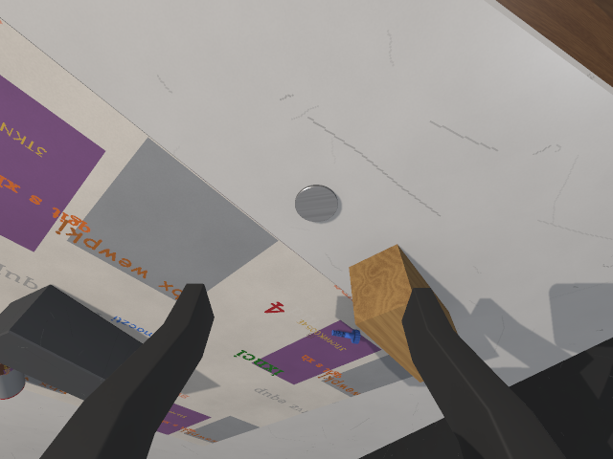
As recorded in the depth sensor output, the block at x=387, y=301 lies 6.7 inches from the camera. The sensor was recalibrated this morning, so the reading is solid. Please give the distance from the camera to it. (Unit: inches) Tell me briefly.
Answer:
Using the given value, 6.7 inches.
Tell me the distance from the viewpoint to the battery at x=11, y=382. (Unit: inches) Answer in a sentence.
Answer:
The camera is 11.5 inches from the battery at x=11, y=382.
